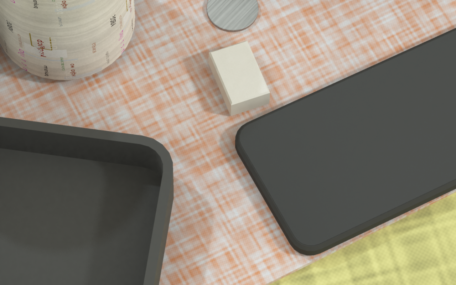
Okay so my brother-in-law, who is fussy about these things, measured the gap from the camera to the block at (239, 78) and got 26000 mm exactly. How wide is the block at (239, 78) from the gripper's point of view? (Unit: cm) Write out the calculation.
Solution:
26000 mm can't be right, so I'll go by the picture.
Distance from the camera ≈ 82.5 cm
Edges: (218, 86), (259, 69)
Apparent span = √((259 - 218)² + (86 - 69)²) = 44 px
Focal length ≈ 1750 px
Real span = distance from the camera × apparent span / focal length = 82.5 × 44 / 1750 = 2.1 cm
